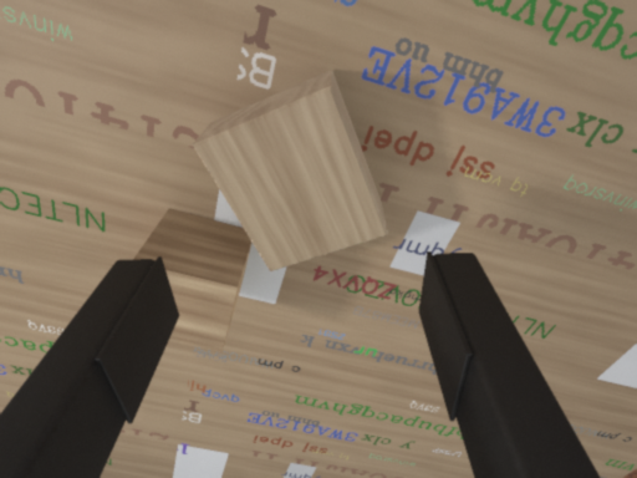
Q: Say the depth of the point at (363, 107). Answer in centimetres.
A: 17.3
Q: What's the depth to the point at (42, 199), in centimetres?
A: 20.6
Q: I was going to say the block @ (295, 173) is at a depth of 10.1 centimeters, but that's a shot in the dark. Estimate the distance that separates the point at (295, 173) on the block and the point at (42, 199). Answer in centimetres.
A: 14.3
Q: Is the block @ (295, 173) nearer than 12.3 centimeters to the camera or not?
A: nope
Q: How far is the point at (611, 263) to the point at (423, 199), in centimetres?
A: 11.5
